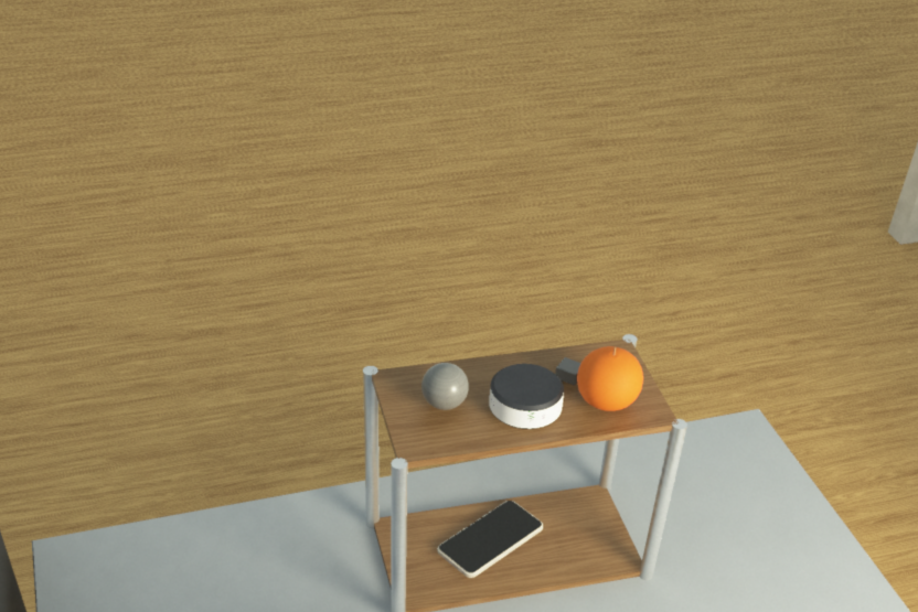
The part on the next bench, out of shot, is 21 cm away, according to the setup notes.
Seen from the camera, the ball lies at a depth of 133 cm.
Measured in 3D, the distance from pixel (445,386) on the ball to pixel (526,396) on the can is 9 cm.
